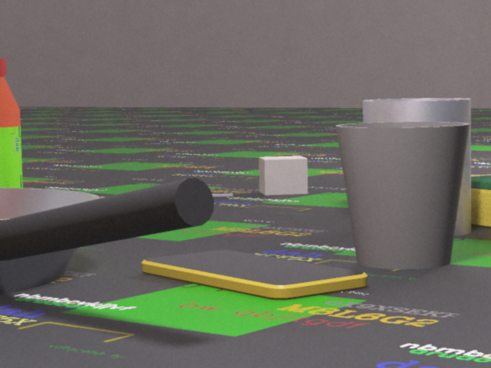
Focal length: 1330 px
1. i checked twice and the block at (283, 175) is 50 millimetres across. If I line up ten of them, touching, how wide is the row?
500 millimetres
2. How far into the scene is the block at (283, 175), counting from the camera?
1383 millimetres
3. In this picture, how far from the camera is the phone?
794 millimetres
